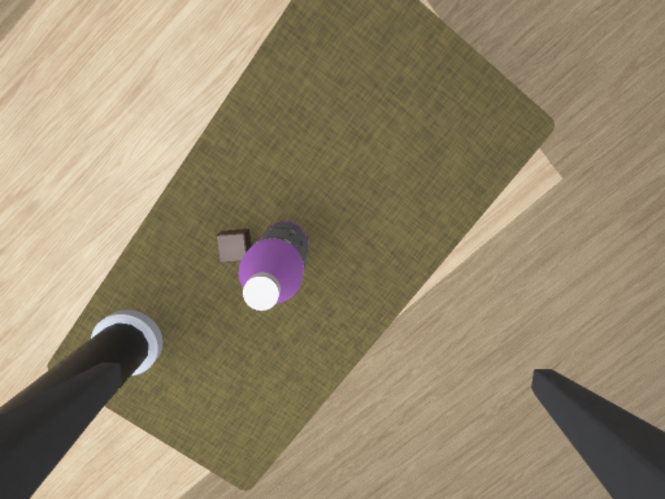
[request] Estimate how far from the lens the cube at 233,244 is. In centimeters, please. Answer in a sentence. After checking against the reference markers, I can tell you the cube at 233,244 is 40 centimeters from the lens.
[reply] The camera depth at the cube at 233,244 is 40 centimeters.
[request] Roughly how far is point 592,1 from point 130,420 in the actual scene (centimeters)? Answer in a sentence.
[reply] The segment joining point 592,1 and point 130,420 has a length of 128 centimeters.
